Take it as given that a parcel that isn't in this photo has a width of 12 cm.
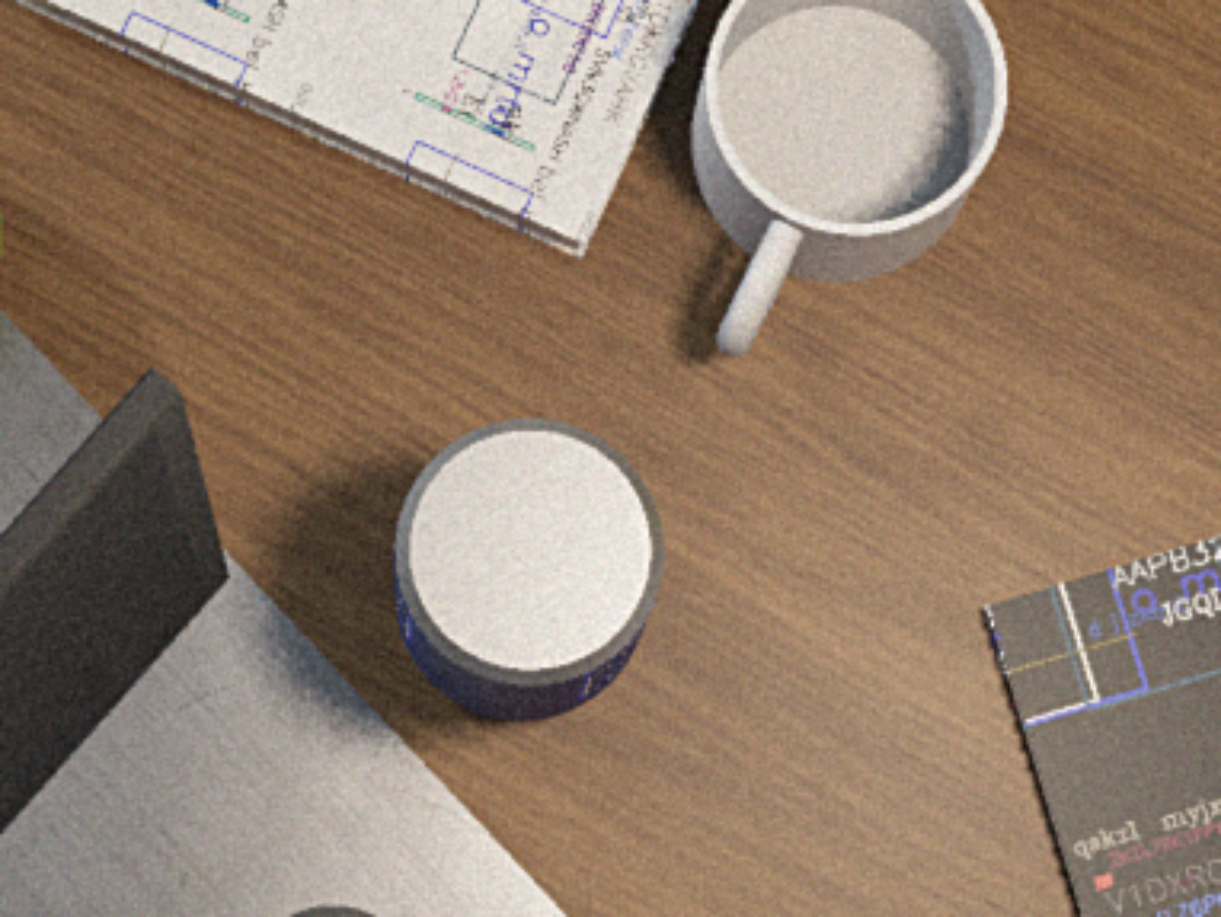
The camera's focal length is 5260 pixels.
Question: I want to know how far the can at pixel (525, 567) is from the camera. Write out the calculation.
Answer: Actual span ≈ 7.2 cm
Opposite edges: (397, 570), (660, 570)
Apparent span = 660 − 397 = 263 px
Distance from the camera = focal length × actual span ÷ apparent span = 5260 × 7.2 ÷ 263 = 144.0 cm
